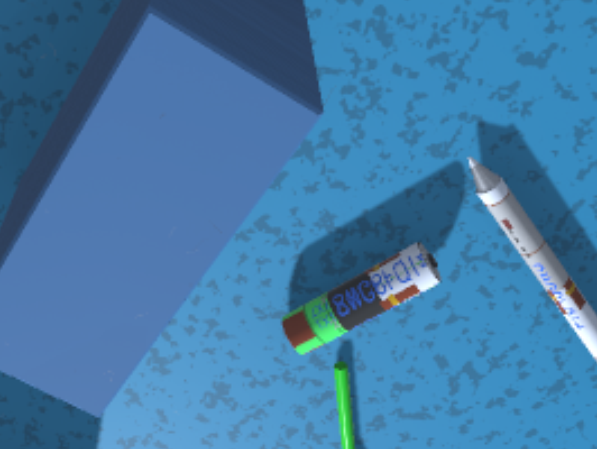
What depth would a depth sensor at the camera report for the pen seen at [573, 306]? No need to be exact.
31 cm
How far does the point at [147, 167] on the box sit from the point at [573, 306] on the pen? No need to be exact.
17 cm
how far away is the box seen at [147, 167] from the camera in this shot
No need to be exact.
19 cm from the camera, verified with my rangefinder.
19 cm
